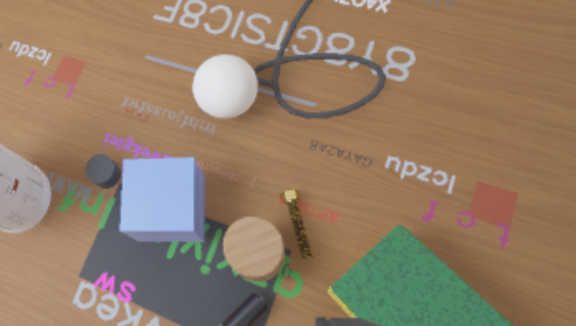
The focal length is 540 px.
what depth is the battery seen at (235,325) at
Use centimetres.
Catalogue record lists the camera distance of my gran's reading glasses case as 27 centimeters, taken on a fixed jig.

38 centimeters

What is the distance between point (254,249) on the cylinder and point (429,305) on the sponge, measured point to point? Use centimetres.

10 centimeters

